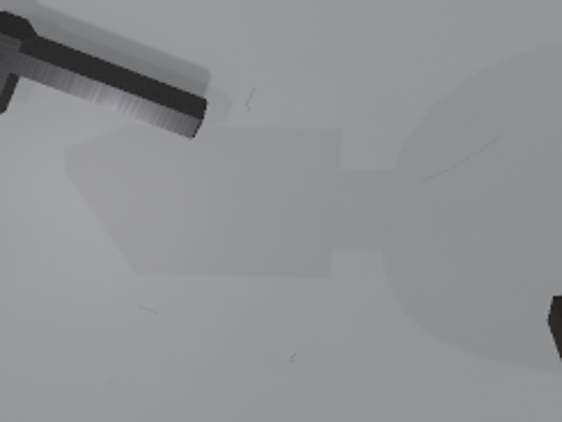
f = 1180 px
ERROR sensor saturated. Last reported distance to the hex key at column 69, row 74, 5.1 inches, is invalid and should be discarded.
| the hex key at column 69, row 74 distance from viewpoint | 7.1 inches |
